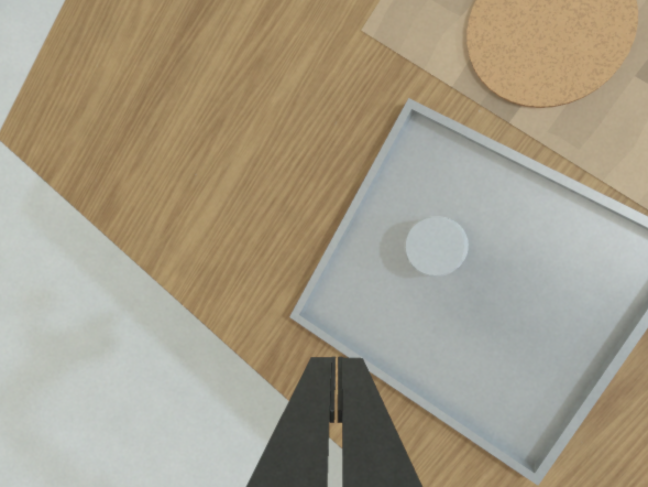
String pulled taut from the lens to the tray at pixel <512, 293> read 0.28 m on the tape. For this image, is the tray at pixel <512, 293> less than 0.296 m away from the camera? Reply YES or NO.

YES

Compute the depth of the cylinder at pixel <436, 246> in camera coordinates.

Seen from the camera, the cylinder at pixel <436, 246> lies at a depth of 0.271 m.

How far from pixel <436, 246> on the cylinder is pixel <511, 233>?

Measured in 3D, the distance from pixel <436, 246> on the cylinder to pixel <511, 233> is 0.046 m.

